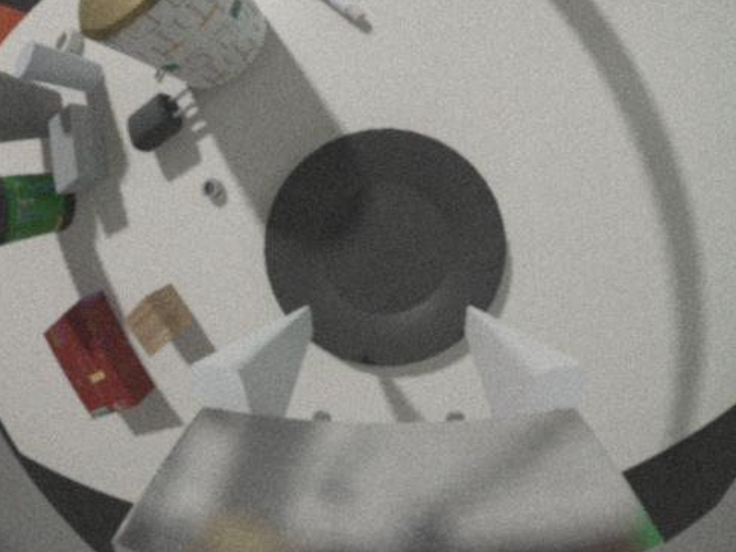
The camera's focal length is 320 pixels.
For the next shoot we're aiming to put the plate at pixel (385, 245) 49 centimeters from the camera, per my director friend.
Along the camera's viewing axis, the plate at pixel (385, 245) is 20 centimeters out.
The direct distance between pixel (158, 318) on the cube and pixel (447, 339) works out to 20 centimeters.
